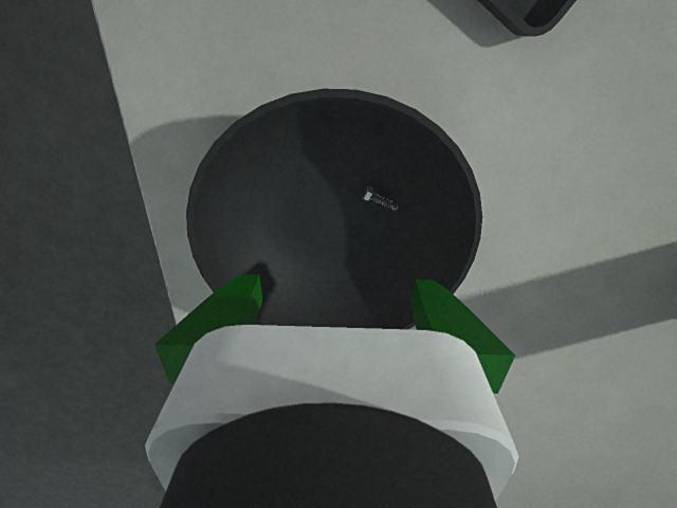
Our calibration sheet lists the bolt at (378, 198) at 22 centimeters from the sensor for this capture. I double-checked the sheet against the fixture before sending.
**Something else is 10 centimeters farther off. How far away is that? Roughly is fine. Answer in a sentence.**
Going by the figure you gave, it's 32 centimeters.

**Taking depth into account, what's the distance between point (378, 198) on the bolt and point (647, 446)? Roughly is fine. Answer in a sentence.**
Between point (378, 198) on the bolt and point (647, 446), the distance is 51 centimeters.

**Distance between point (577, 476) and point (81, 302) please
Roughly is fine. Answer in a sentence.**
The vector from point (577, 476) to point (81, 302) has a length of 180 centimeters.

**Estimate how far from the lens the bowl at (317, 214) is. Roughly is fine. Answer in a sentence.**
The bowl at (317, 214) is at a depth of 23 centimeters.

